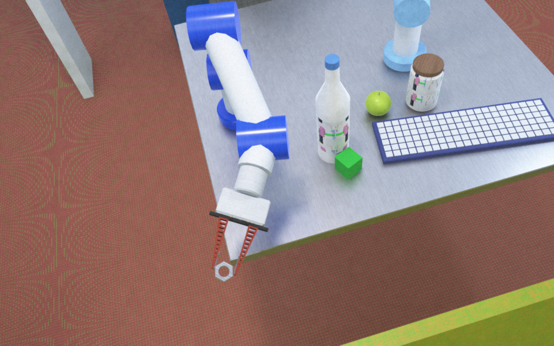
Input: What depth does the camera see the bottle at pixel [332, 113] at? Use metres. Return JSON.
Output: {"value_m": 1.056}
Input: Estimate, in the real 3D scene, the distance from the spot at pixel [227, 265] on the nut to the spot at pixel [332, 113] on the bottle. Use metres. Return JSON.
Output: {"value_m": 0.4}
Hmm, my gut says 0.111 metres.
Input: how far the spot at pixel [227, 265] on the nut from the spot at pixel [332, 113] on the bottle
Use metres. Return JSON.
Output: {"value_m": 0.4}
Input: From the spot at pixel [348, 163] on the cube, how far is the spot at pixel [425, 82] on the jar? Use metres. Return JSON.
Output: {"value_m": 0.278}
